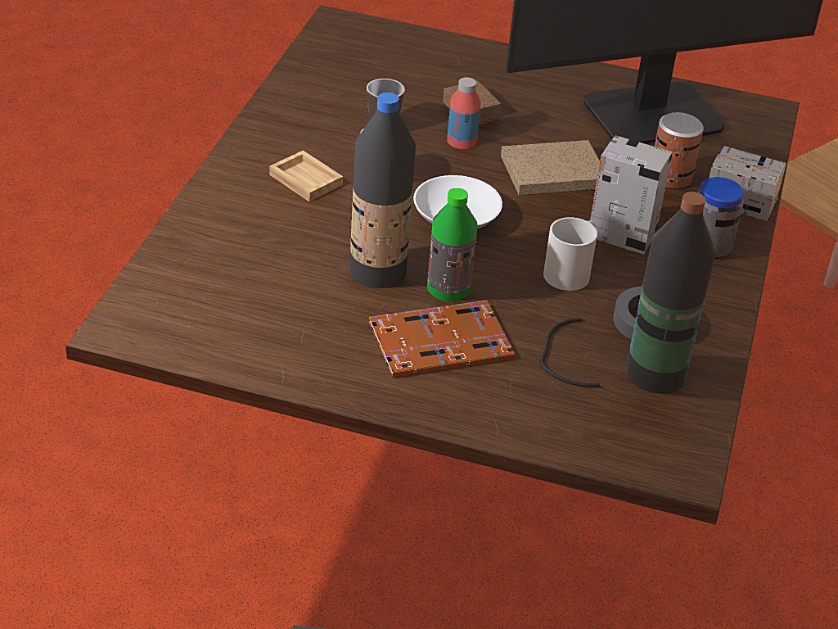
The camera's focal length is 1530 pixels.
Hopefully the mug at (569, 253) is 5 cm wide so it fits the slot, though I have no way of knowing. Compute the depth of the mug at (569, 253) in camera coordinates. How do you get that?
Real size ≈ 7.1 cm
Opposite edges: (546, 250), (592, 257)
Size in the image = √((592 − 546)² + (257 − 250)²) = 47 px
Distance = focal length × real size ÷ size in the image = 1530 × 7.1 ÷ 47 = 231.1 cm
